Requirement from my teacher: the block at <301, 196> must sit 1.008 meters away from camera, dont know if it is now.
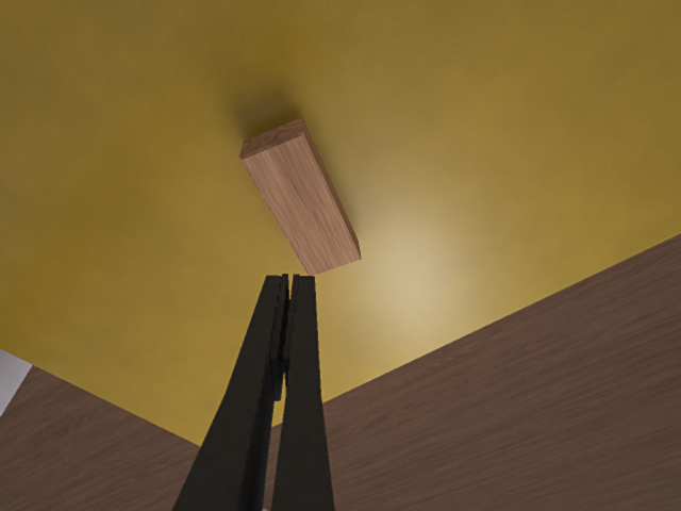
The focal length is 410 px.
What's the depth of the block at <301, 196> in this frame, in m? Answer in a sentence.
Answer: I'd estimate 0.184 m.
